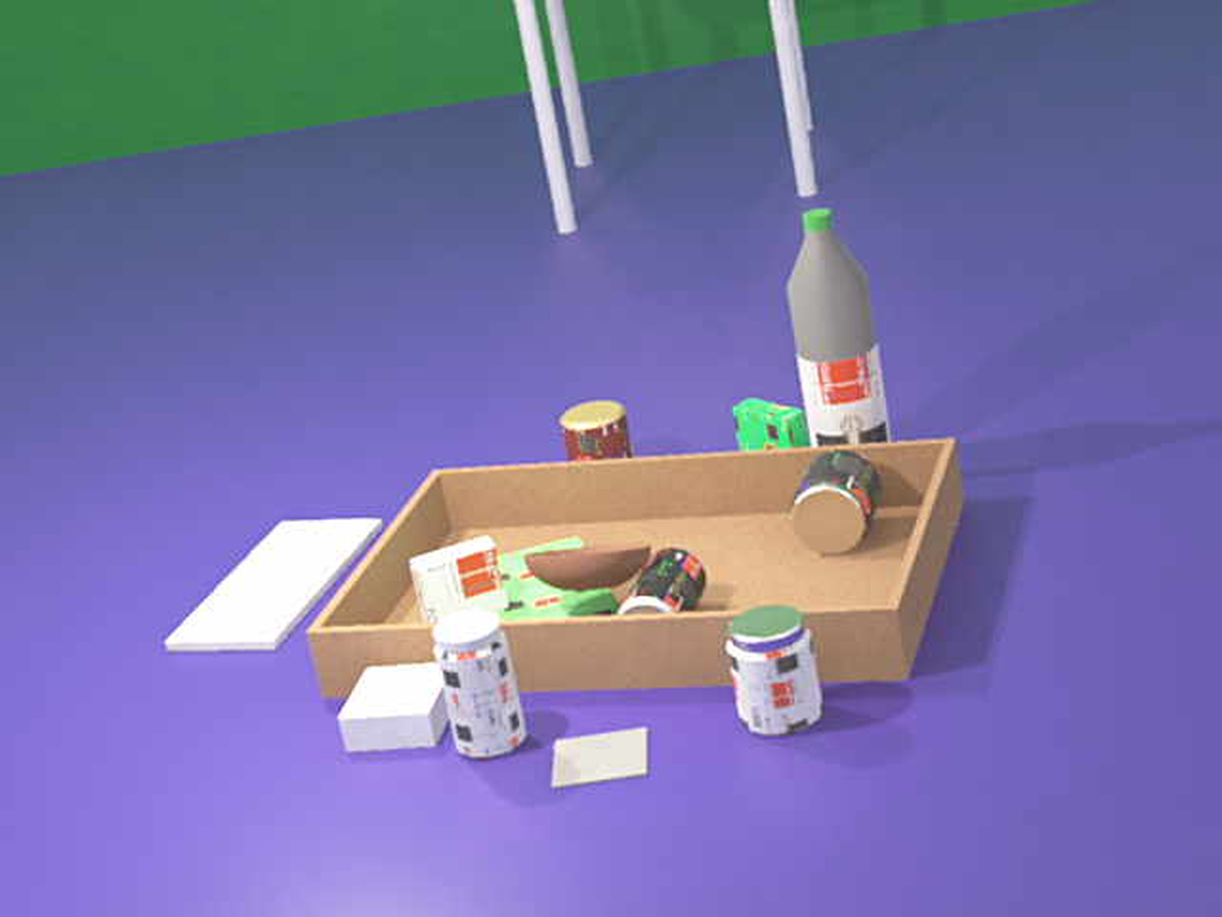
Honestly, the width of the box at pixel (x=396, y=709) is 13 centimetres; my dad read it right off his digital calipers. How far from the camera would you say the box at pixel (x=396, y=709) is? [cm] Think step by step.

Real span = 13.0 cm (your figure)
Opposite edges: (342, 711), (445, 704)
Span in pixels = √((445 - 342)² + (711 - 704)²) = 103 px
Focal length ≈ 2490 px
Depth = focal length × real span / span in pixels = 2490 × 13.0 / 103 = 314.3 cm
